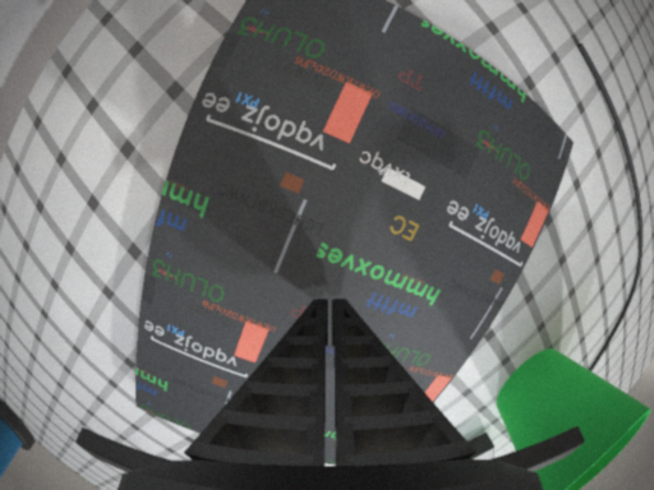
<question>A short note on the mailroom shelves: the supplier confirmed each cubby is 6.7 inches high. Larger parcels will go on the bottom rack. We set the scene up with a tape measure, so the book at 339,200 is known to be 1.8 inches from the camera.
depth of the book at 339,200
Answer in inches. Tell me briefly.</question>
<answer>Using the given value, 1.8 inches.</answer>
